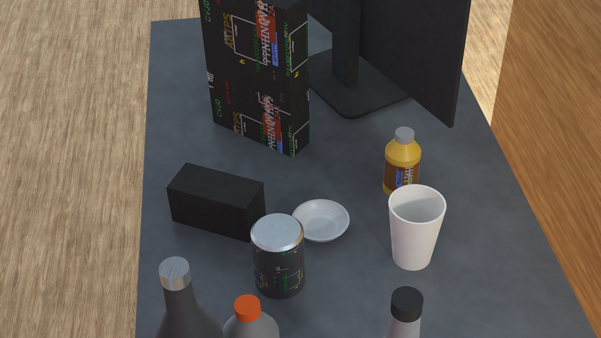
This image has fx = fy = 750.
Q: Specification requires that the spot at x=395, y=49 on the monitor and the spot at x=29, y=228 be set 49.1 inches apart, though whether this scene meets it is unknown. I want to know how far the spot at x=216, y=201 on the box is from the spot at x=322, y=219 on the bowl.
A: 7 inches.
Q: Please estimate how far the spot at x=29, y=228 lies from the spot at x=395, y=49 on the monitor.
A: 57.4 inches.
